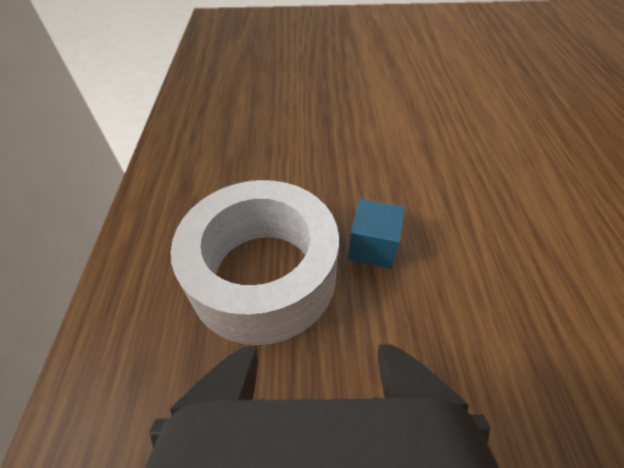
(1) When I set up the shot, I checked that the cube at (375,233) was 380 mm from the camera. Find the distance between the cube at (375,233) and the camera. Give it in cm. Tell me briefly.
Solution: The camera is 38 cm from the cube at (375,233).
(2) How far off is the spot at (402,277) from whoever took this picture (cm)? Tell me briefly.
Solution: 40.5 cm.
